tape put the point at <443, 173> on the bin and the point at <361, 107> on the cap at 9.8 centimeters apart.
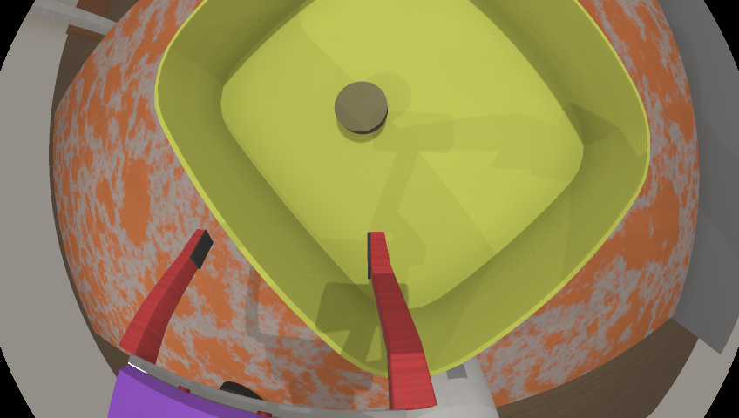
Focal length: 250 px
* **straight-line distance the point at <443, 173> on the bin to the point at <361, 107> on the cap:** 9.8 centimeters
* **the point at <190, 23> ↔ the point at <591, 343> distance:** 66.2 centimeters
